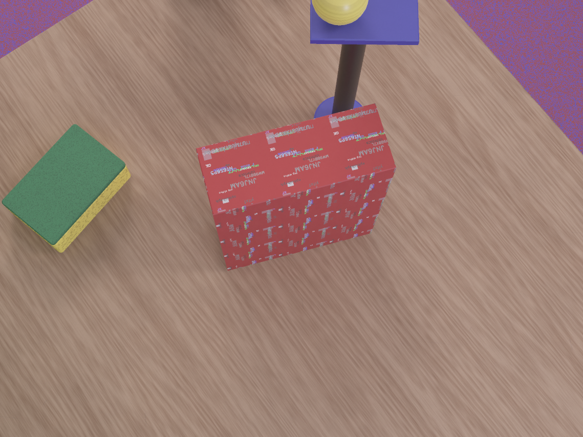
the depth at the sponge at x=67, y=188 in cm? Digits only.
87.7

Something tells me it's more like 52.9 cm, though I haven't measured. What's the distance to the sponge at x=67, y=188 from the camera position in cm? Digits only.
87.7

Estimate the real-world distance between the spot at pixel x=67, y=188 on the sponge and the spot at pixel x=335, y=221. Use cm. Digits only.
27.7

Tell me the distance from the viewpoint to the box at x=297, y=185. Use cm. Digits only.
70.4

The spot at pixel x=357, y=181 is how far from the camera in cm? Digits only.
71.7

